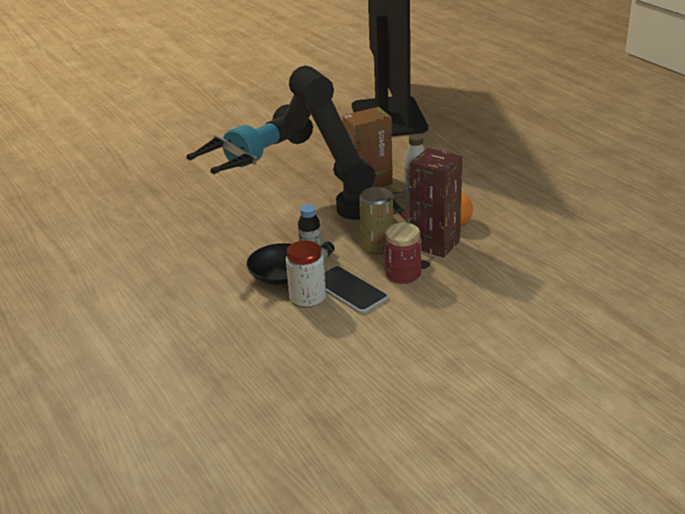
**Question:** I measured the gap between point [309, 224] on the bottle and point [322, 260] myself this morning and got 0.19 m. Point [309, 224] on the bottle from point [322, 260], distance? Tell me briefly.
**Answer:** 0.19 m

